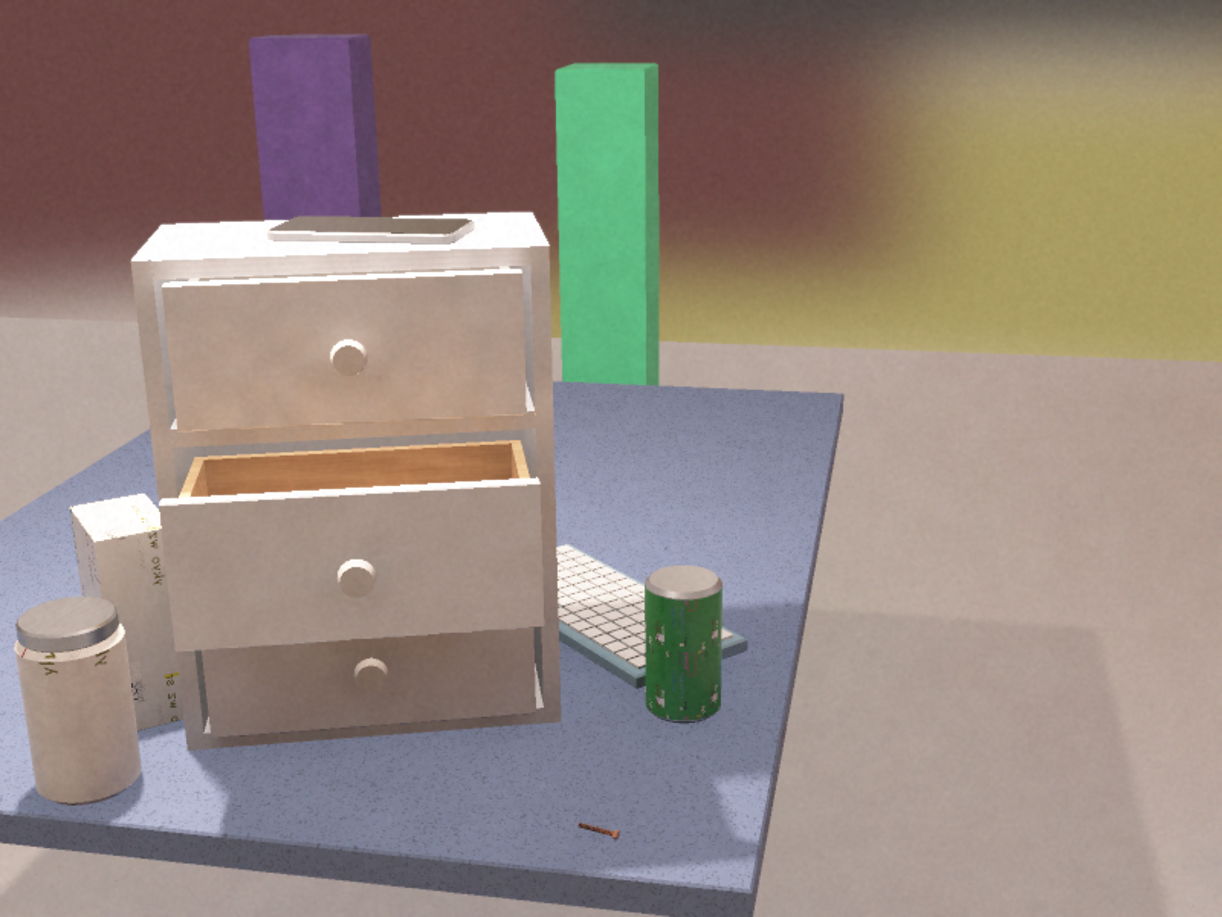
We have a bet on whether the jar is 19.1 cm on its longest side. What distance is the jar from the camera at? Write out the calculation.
Actual size ≈ 16.1 cm
Endpoints: (63, 598), (94, 803)
Apparent size = sqrt((94 - 63)^2 + (803 - 598)^2) = 207 px
Focal length ≈ 1500 px
Depth = focal length * actual size / apparent size = 1500 * 16.1 / 207 = 116.7 cm
